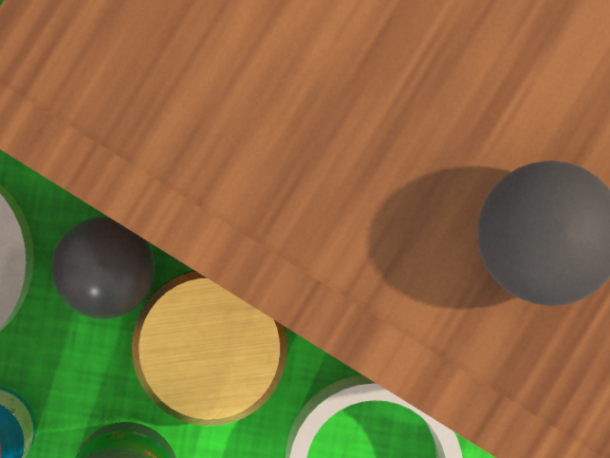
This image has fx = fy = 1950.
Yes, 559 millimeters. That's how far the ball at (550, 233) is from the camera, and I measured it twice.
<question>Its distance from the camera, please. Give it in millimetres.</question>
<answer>The depth is 559 millimeters.</answer>
